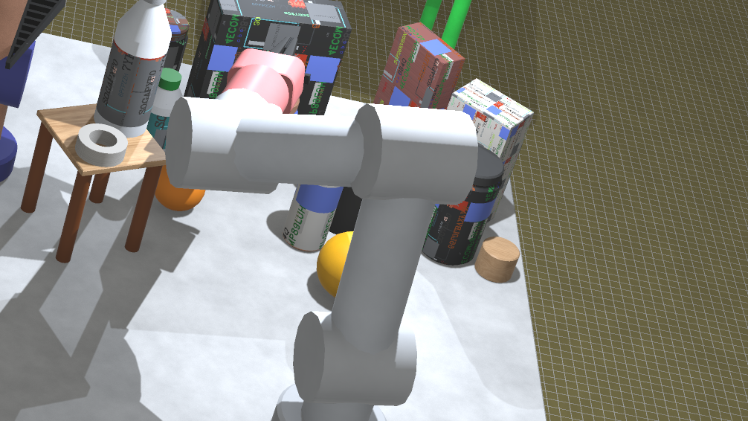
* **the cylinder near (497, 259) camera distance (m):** 2.78
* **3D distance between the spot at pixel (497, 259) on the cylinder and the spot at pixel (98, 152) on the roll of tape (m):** 0.54
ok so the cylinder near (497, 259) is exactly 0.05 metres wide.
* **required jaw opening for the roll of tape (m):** 0.06
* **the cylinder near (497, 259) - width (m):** 0.05
